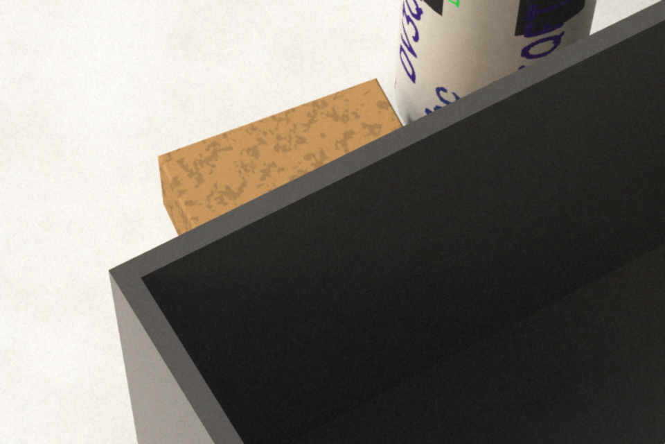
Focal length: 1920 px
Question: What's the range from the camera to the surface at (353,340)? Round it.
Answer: Approximately 19 in

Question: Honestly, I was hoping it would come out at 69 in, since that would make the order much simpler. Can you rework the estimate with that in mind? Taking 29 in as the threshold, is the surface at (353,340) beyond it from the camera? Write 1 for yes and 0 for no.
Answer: 0

